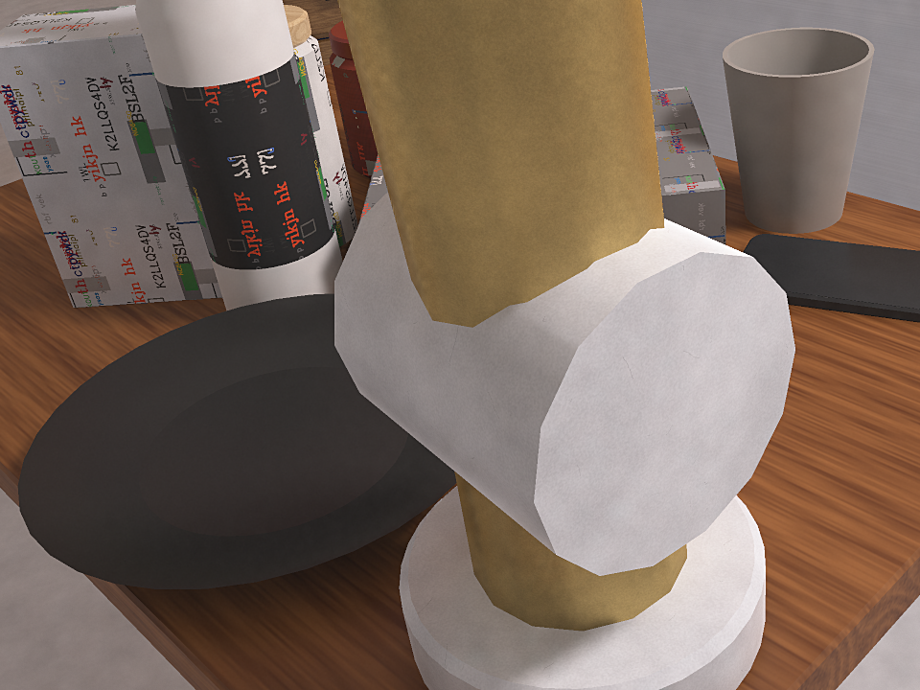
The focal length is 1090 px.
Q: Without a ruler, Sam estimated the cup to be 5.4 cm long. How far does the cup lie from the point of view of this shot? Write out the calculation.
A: Real size ~ 13.1 cm
Edge pixels: (798, 28), (798, 233)
Apparent size = 233 - 28 = 205 px
Depth = focal length * real size / apparent size = 1090 * 13.1 / 205 = 69.7 cm
